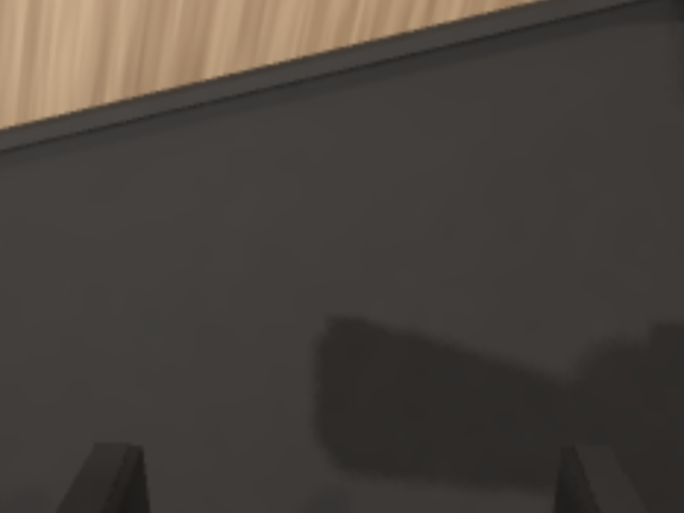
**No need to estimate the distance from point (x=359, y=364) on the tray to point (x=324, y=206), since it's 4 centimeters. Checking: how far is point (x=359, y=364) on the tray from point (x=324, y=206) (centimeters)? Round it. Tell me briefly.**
That's given as 4 centimeters.

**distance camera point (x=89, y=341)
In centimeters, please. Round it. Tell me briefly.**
The camera is 20 centimeters from point (x=89, y=341).

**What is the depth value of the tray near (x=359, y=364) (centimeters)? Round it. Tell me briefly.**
The depth is 20 centimeters.

